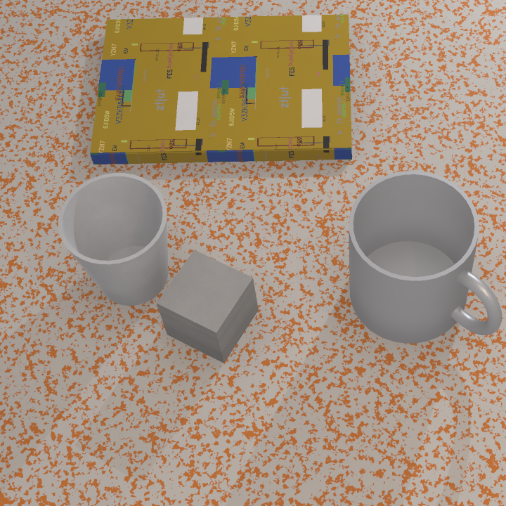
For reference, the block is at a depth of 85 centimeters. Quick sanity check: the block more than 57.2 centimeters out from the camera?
yes
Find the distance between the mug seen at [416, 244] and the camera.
The camera is 93.5 centimeters from the mug seen at [416, 244].
